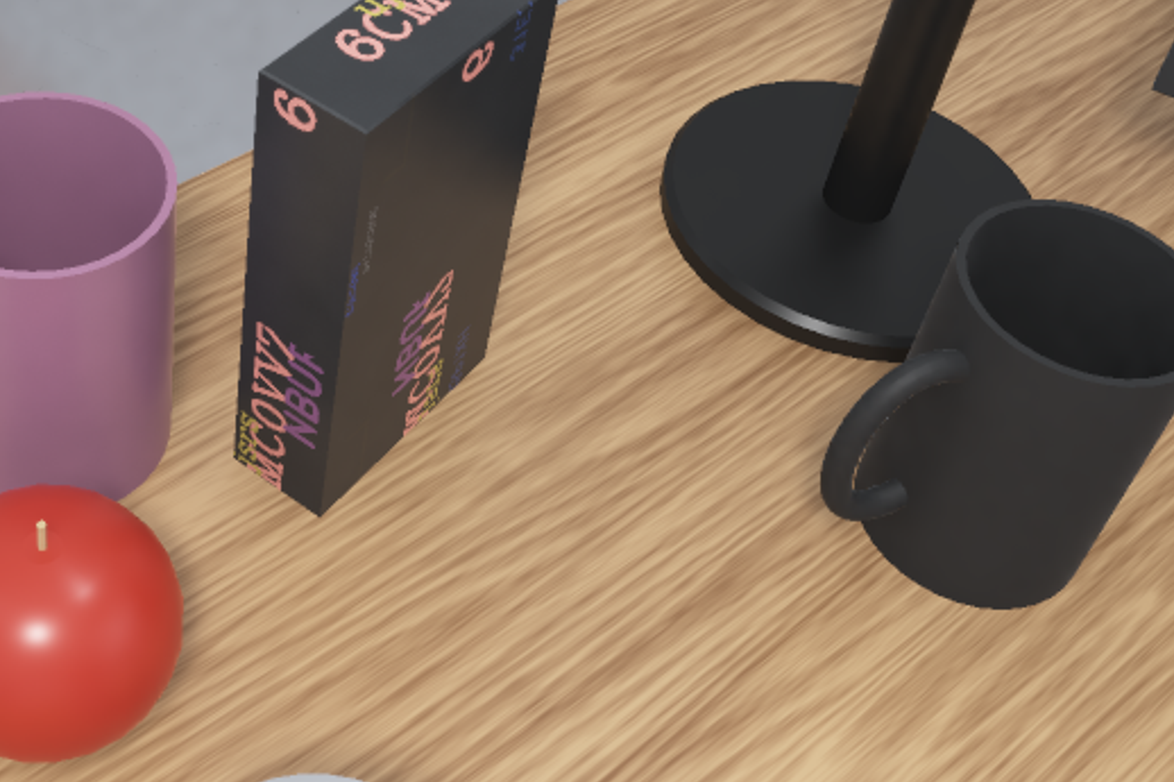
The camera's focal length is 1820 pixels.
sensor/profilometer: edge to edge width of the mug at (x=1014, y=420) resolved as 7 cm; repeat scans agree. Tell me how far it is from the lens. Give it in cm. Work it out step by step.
Actual size = 7.0 cm (from the question)
Edges: (919, 334), (1134, 473)
Apparent size = √((1134 − 919)² + (473 − 334)²) = 256 px
Depth = focal length × actual size ÷ apparent size = 1820 × 7.0 ÷ 256 = 49.8 cm
